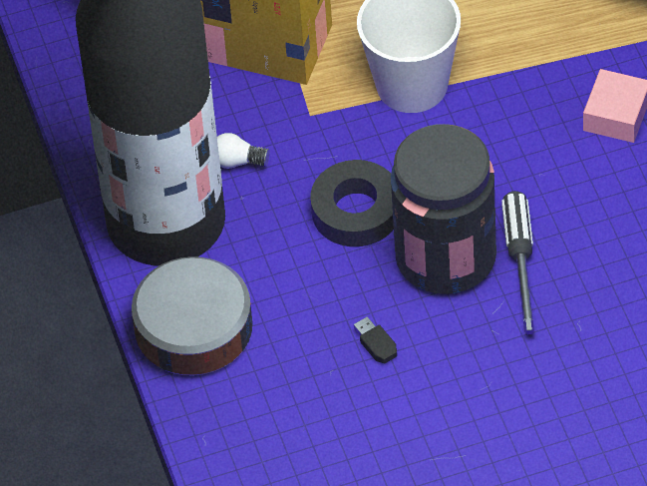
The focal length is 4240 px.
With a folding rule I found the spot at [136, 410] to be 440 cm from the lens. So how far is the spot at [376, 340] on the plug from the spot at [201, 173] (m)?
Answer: 0.18 meters.
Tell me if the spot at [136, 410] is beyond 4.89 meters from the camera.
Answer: Nope.
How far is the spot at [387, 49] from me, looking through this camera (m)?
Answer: 3.39 meters.
